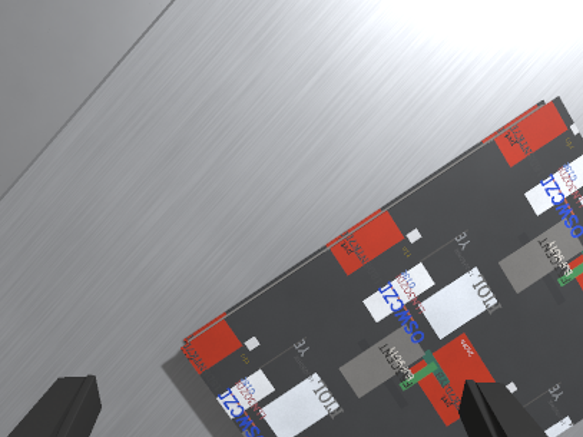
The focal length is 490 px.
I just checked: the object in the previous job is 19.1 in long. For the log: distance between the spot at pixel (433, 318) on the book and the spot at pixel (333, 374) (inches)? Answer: 2.1
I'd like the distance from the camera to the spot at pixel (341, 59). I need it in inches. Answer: 9.1
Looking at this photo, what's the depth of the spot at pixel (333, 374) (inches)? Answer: 9.1
